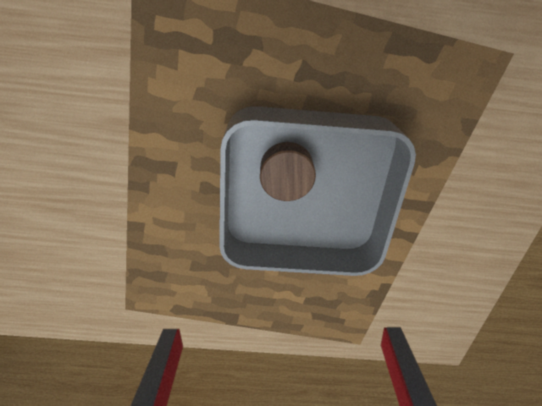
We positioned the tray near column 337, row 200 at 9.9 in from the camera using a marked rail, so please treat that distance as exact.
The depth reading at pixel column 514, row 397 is 51.3 in.
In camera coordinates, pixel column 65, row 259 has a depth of 11.1 in.
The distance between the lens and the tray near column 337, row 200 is 9.9 in.
